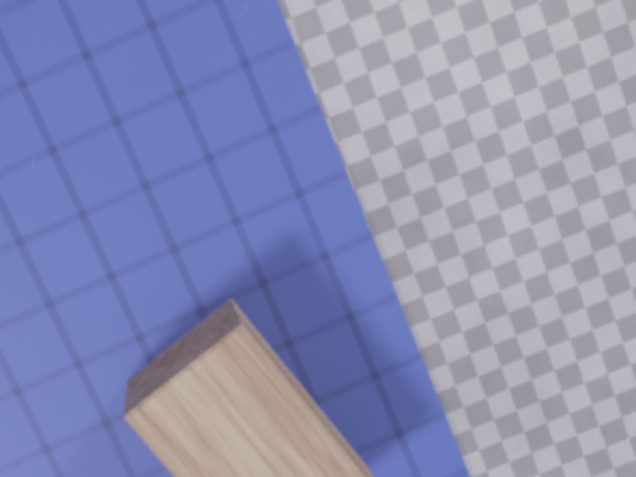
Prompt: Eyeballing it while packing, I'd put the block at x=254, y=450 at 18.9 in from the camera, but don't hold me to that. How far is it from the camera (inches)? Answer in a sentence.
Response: I'd say 12.5 in.

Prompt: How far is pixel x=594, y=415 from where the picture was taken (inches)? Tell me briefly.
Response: Depth: 15.2 in.

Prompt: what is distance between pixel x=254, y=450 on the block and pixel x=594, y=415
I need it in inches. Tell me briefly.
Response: Around 5.4 in, point to point.

